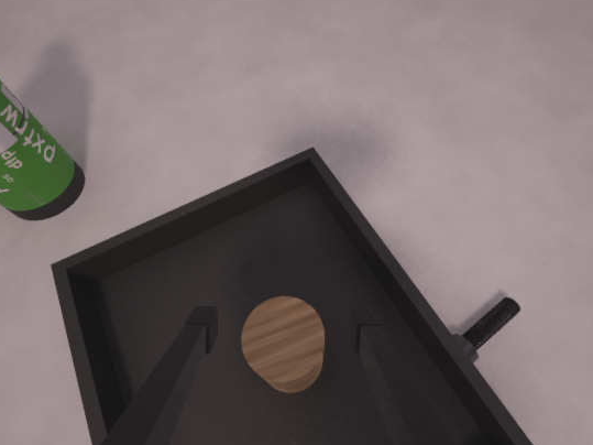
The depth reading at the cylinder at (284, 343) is 16.8 cm.
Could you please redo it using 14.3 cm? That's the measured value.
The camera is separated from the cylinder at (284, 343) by 14.3 cm.
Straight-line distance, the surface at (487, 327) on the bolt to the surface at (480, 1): 31.5 cm.
